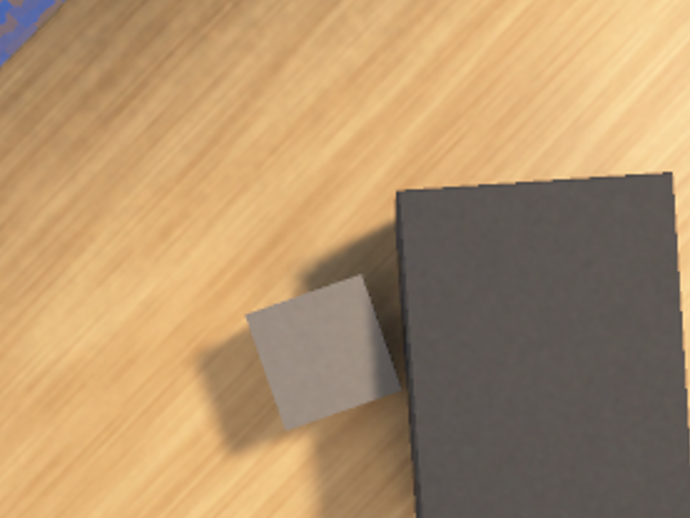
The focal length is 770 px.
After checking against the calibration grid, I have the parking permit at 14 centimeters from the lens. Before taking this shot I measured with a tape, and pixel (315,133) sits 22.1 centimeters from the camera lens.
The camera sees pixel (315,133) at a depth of 22.1 centimeters.
